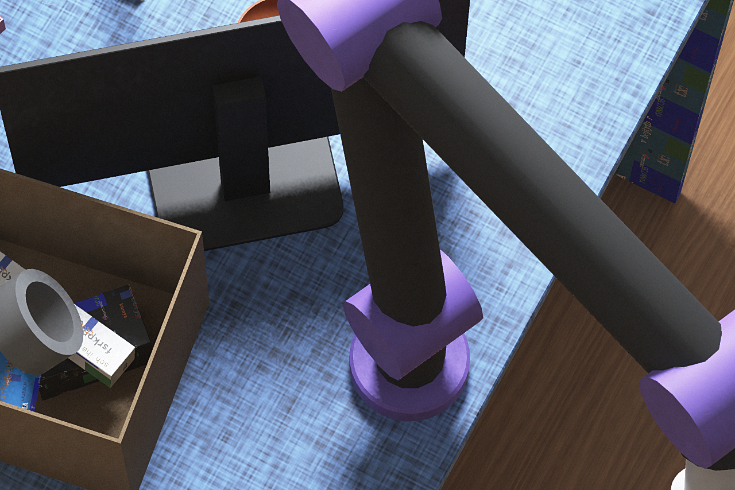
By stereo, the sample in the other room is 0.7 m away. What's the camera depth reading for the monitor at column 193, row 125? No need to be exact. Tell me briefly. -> Roughly 3.4 m.
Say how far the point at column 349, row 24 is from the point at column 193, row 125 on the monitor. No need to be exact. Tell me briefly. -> Close to 0.7 m.
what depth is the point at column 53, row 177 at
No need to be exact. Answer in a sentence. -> It's about 3.4 m away.
